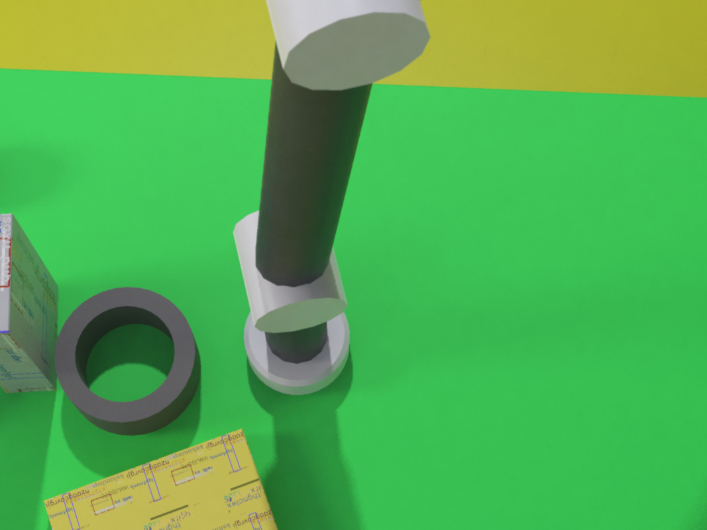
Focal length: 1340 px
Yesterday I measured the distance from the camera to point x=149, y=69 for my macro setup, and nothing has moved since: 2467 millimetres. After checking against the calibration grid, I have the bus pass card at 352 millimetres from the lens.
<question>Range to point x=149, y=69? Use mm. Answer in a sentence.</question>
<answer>The stated value is 2467 millimetres.</answer>
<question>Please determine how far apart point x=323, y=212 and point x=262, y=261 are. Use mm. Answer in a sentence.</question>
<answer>It comes to 144 millimetres.</answer>
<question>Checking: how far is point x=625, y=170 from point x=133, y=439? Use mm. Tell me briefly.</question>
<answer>626 millimetres</answer>
